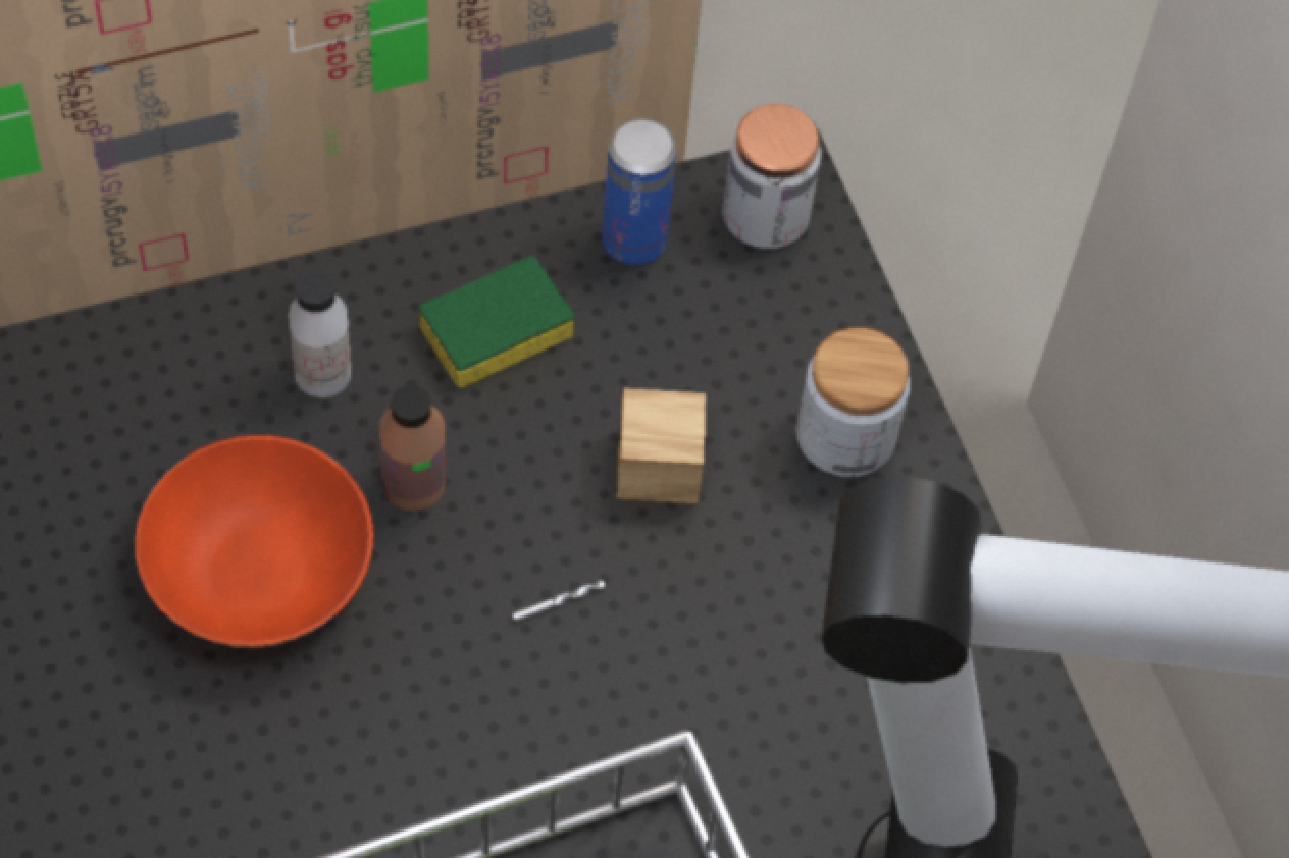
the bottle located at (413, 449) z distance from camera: 2 m
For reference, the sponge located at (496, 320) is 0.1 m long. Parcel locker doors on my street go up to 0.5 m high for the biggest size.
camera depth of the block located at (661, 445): 1.9 m
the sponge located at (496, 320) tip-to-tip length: 0.1 m
